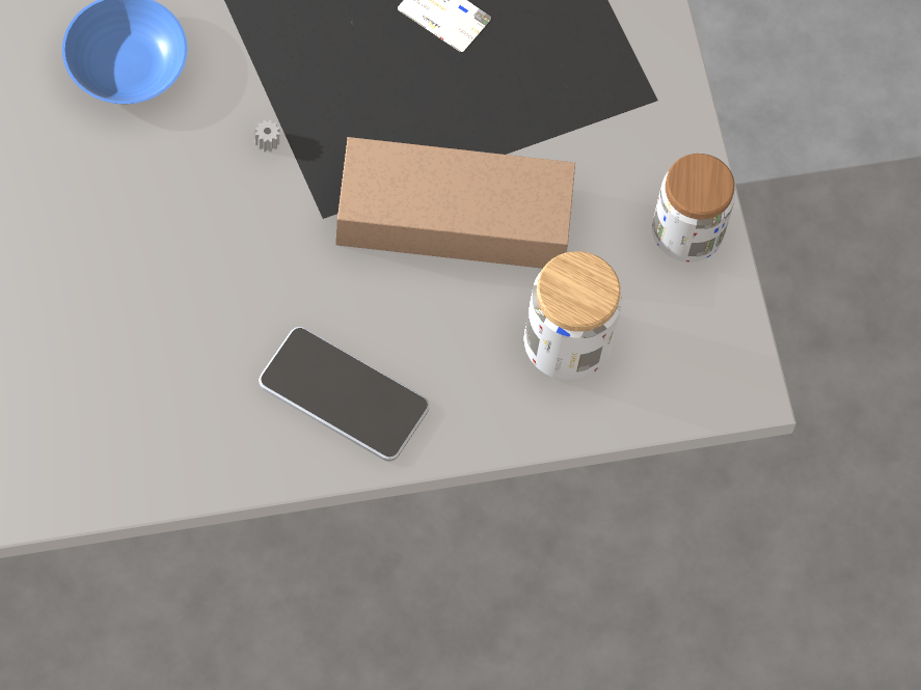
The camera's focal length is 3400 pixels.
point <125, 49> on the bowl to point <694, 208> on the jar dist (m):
0.63
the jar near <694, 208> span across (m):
0.07
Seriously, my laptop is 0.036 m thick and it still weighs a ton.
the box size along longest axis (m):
0.23
